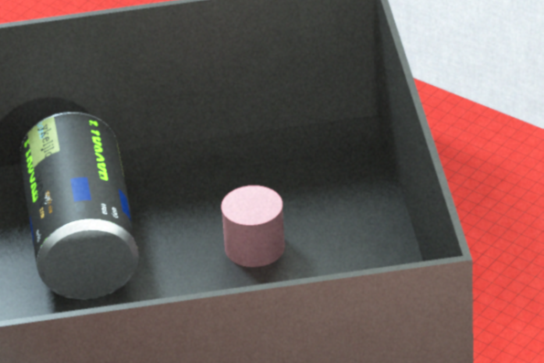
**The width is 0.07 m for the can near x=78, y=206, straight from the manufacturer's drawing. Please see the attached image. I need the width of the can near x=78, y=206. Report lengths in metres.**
0.07 m

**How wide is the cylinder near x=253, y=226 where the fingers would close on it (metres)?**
0.04 m

